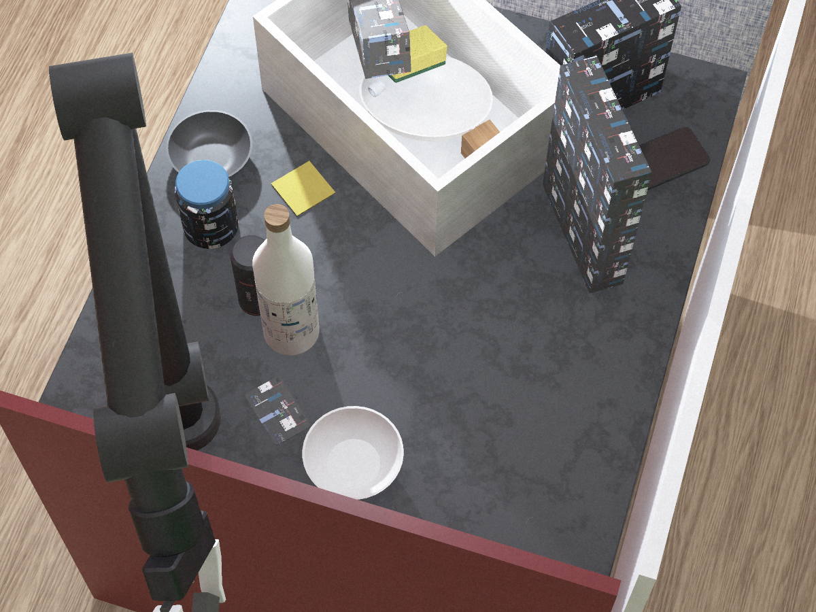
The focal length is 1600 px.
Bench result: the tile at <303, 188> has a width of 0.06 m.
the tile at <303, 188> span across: 0.06 m.
